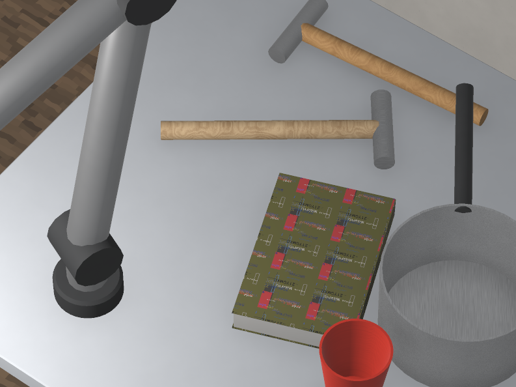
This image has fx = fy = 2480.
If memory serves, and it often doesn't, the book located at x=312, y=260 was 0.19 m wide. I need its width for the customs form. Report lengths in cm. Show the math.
Depth ≈ 305.8 cm
Edge pixels: (254, 245), (373, 281)
Size in pixels = √((373 - 254)² + (281 - 245)²) = 124 px
Physical size = depth · size in pixels / focal length = 305.8 · 124 / 2480 = 15.3 cm
